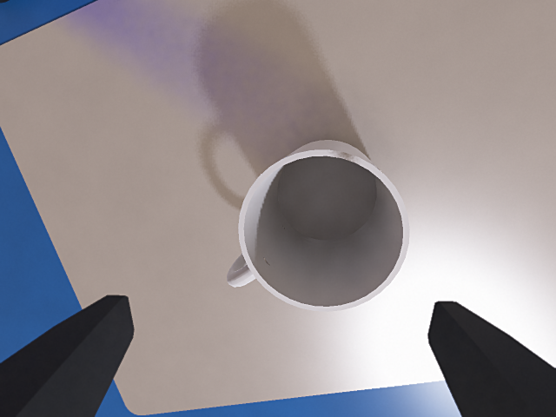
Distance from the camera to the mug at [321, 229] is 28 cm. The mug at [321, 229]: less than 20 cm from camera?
No
